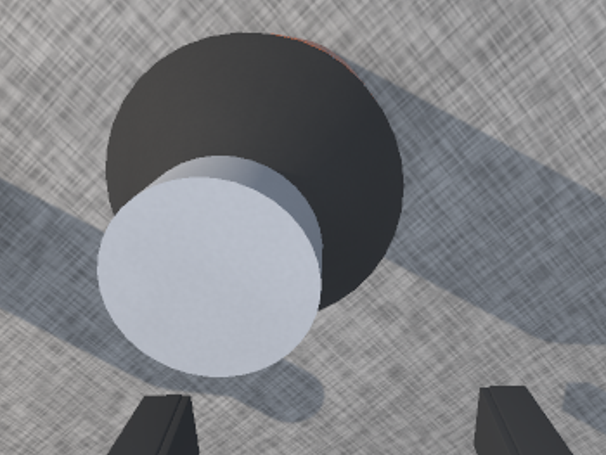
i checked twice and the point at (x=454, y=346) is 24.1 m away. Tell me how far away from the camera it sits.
About 24.1 cm, going by the photo. Is 24.1 m a typo?
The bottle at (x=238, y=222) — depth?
About 6.6 cm.
